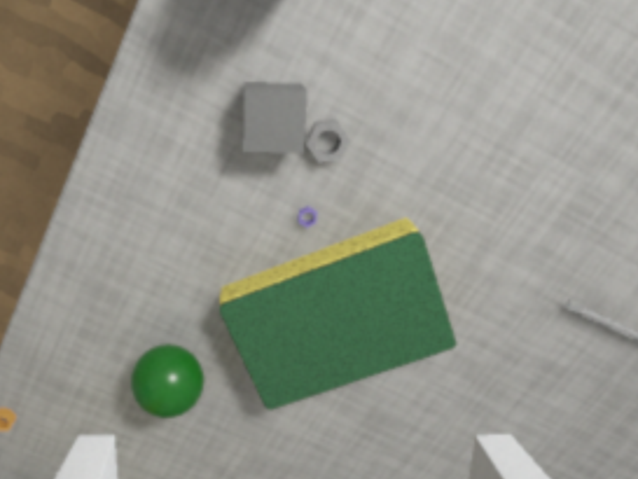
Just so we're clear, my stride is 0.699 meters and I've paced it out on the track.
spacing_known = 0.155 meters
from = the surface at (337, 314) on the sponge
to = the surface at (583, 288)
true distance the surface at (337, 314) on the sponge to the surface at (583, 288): 0.155 meters
